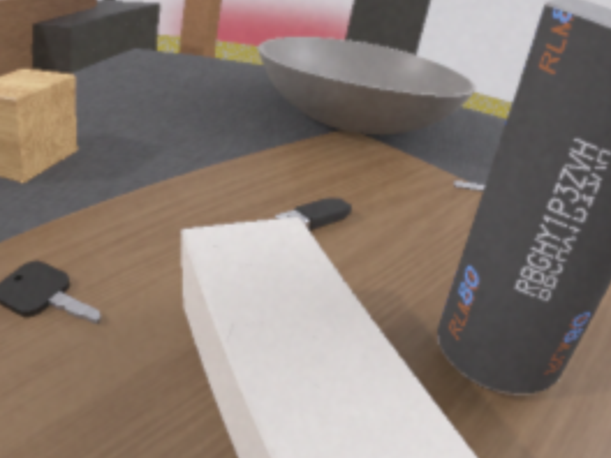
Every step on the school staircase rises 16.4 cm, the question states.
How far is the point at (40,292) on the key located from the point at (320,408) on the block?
Roughly 13.3 cm.
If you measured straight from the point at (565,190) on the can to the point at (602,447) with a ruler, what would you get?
Roughly 9.7 cm.
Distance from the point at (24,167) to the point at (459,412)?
Roughly 25.6 cm.
